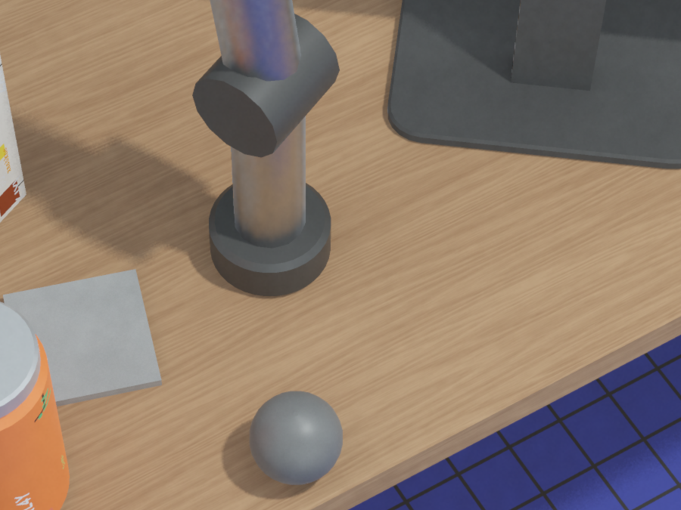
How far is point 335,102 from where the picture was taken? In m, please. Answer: 1.43 m
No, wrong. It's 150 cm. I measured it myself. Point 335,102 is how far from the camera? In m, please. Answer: 1.5 m
